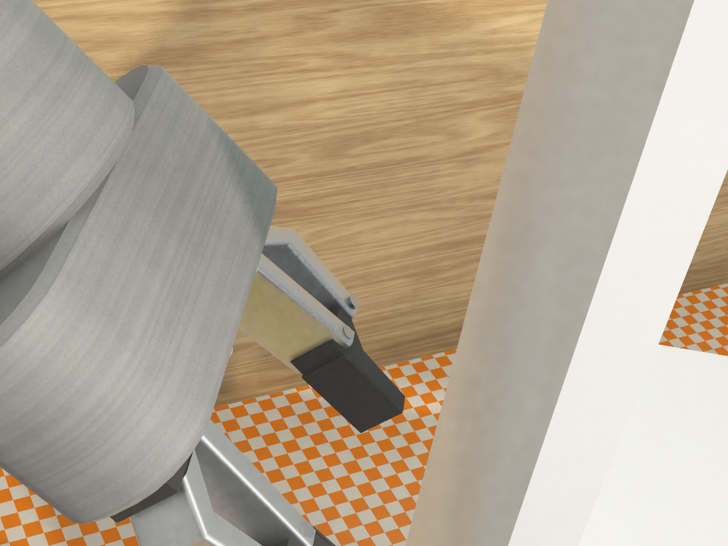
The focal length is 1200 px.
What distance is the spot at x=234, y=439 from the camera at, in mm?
678 mm.

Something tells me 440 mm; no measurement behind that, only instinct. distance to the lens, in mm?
678 mm.

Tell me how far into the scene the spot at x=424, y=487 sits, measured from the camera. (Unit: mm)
470 mm.

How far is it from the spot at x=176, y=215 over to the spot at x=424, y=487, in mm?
202 mm.

